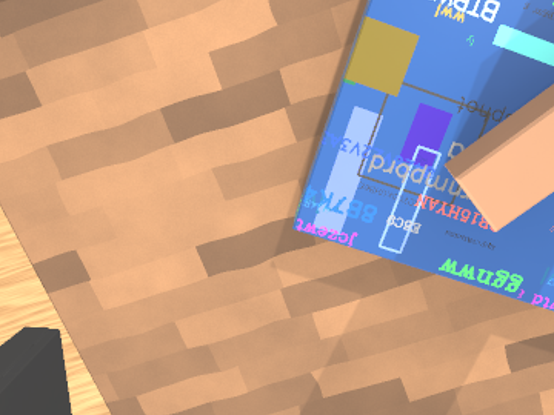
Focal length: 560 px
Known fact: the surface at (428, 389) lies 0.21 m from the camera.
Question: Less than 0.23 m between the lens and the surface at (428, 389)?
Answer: Yes.

